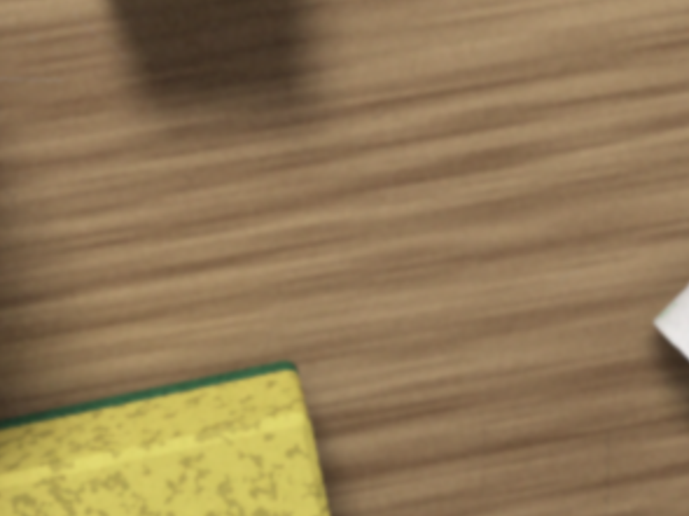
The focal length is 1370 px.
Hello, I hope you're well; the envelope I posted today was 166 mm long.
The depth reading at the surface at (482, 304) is 322 mm.
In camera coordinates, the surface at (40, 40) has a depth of 294 mm.
